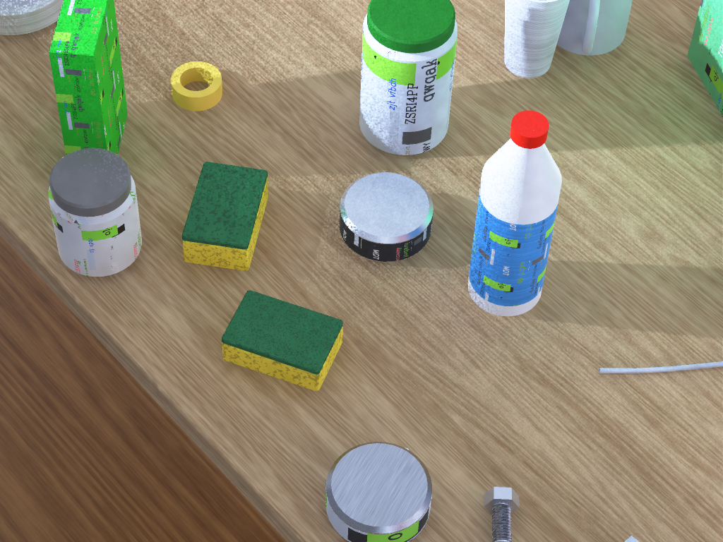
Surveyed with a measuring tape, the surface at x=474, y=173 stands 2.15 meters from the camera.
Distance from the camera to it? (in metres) 2.15 metres.
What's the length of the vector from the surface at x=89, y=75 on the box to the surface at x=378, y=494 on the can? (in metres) 0.61 metres.
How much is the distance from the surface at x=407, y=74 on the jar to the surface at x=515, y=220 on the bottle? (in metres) 0.28 metres.
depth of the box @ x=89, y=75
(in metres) 1.97 metres.
